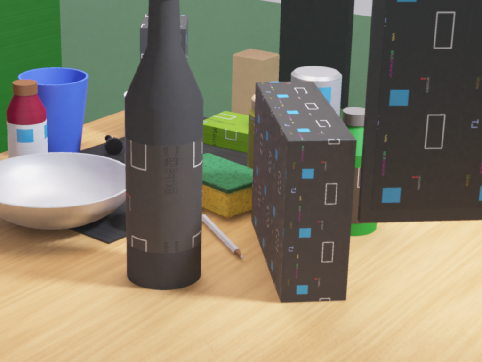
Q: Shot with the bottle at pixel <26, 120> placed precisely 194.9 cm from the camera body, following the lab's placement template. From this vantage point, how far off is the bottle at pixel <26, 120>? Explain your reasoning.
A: Depth ≈ 194.9 cm (from the question)
So the depth is 194.9 cm.
